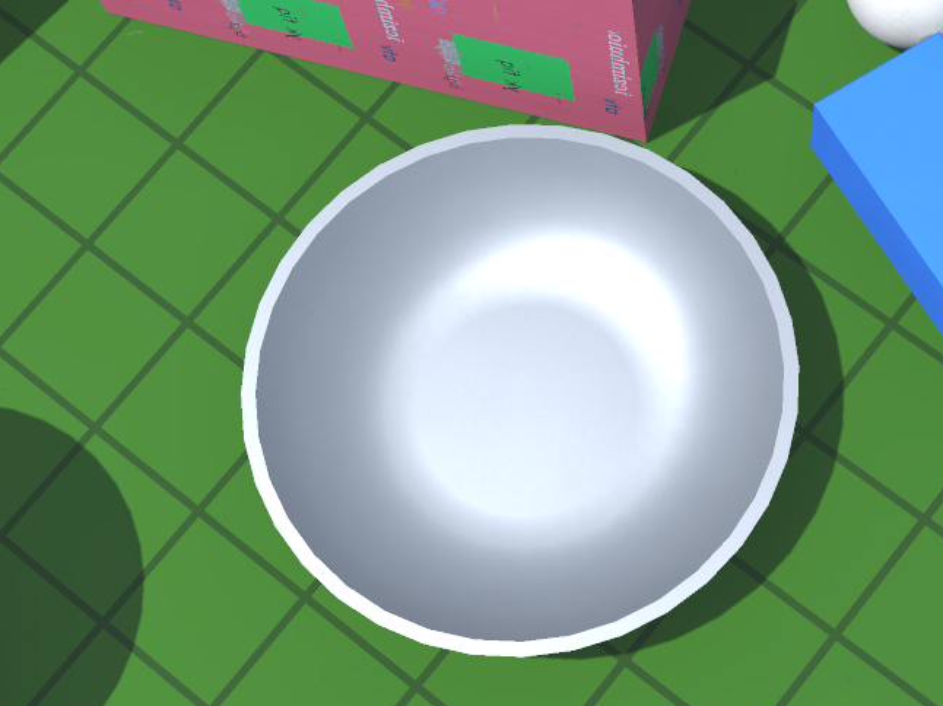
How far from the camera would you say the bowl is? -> 424 mm
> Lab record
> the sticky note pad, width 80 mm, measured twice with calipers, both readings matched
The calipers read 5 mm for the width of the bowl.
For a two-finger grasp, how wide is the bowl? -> I think there's been a mix-up: it looks like 113 mm, not 5 mm.
